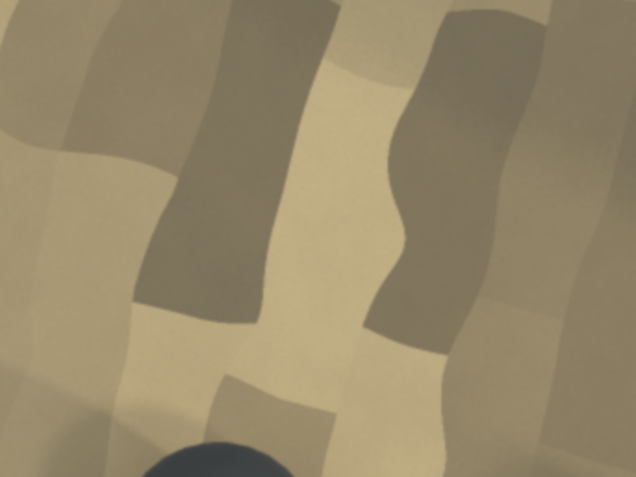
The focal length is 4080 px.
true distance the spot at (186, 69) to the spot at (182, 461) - 9.4 cm
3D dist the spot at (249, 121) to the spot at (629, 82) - 7.9 cm
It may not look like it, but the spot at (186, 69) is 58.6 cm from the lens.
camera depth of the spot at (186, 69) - 58.6 cm
